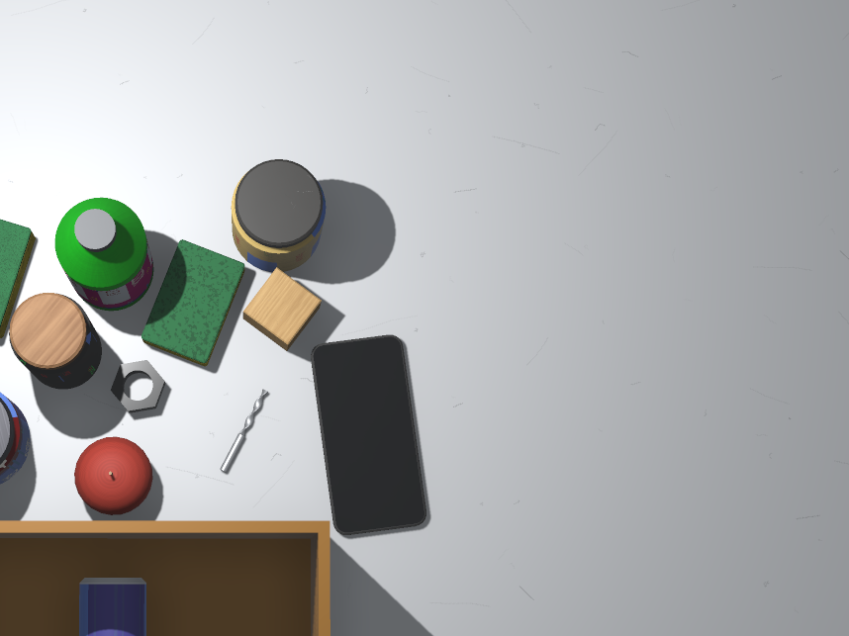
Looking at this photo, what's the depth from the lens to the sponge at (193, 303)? 1.58 m
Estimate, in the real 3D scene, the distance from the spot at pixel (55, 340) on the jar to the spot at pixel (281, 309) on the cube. 0.2 m
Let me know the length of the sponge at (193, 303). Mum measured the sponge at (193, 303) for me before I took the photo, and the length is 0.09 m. 0.09 m
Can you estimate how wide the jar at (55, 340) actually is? 0.06 m
